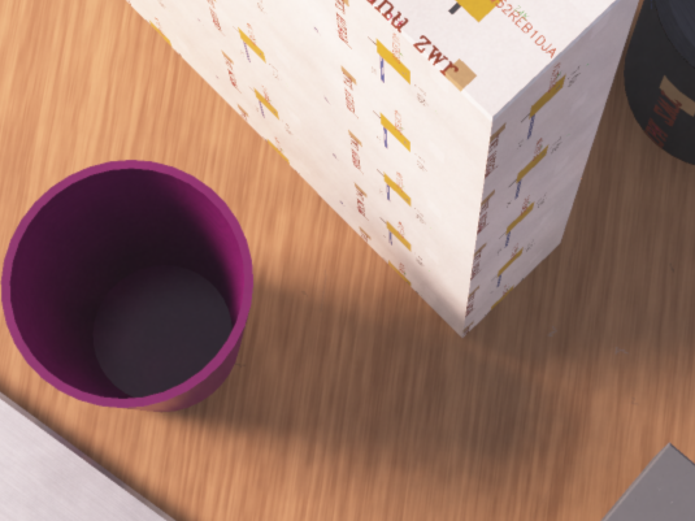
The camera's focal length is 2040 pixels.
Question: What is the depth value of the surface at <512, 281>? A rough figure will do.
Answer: 30 inches.

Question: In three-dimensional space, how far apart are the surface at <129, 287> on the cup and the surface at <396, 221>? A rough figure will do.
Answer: 5 inches.

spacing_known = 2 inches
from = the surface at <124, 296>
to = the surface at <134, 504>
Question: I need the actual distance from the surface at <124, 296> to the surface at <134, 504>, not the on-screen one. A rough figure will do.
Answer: 2 inches.

